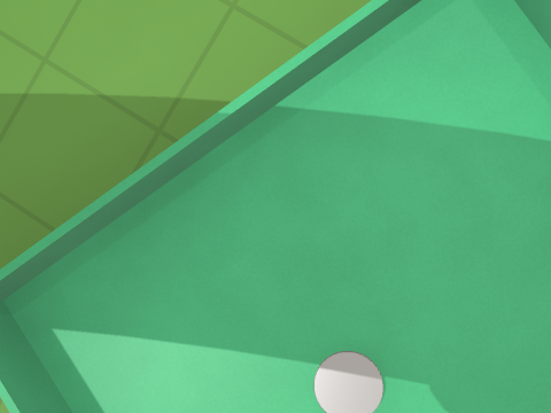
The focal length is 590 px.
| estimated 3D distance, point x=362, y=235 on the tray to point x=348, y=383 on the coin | 1.9 inches. |
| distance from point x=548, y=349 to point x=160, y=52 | 6.5 inches. |
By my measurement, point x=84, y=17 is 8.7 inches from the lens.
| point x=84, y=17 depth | 8.7 inches. |
